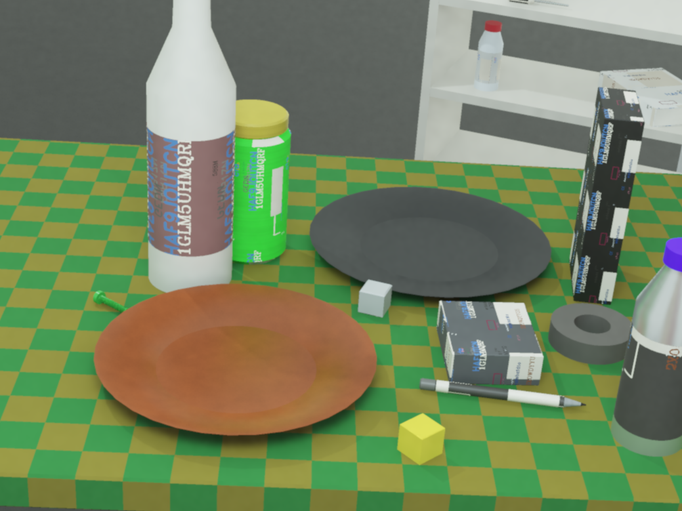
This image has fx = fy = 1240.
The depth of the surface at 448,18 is 228.6 centimetres.
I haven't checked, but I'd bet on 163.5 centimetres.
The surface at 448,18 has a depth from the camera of 228.6 centimetres.
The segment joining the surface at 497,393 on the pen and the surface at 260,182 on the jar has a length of 30 centimetres.
